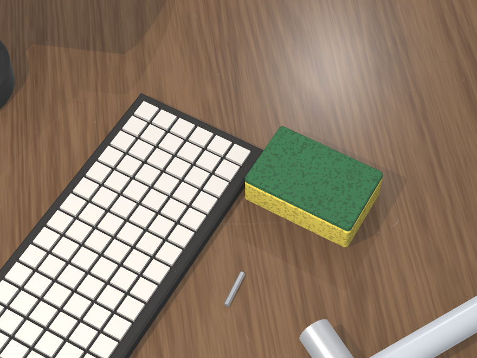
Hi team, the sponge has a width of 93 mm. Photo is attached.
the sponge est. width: 93 mm
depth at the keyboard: 1158 mm
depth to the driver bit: 1143 mm
